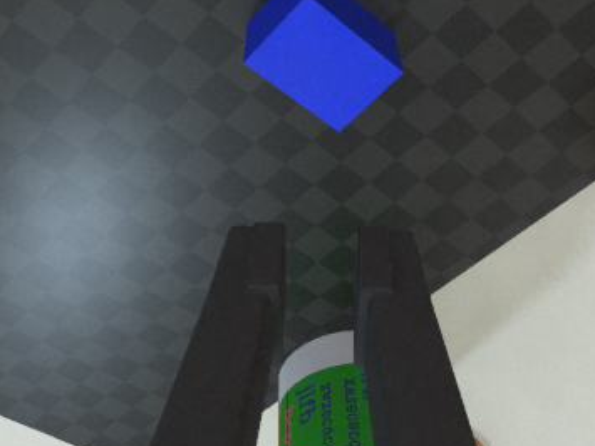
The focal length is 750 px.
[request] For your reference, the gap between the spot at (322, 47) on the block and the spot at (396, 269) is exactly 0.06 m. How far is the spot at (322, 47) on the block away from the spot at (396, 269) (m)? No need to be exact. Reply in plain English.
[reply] It comes to 0.06 m.
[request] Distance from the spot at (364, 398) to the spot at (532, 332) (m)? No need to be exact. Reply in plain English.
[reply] I get 0.06 m.
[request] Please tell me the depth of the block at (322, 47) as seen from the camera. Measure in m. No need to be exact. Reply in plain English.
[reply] That's 0.16 m.
